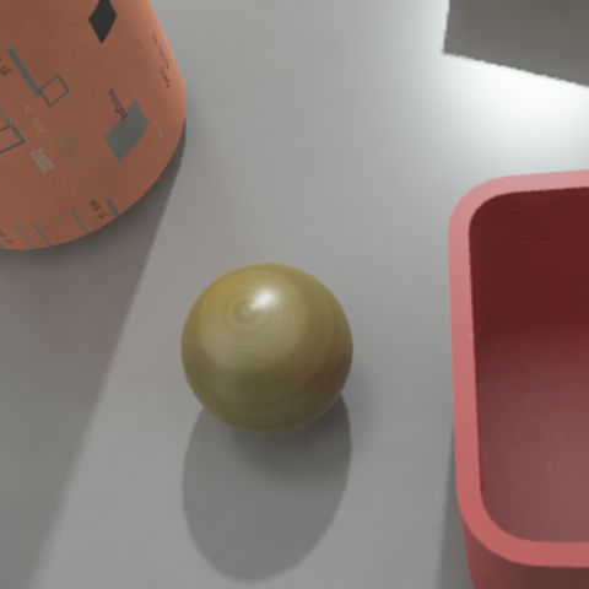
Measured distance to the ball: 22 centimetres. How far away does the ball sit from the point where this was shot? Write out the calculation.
Depth = 22.0 cm, as given
There's nothing to calculate: the depth is 22.0 cm.
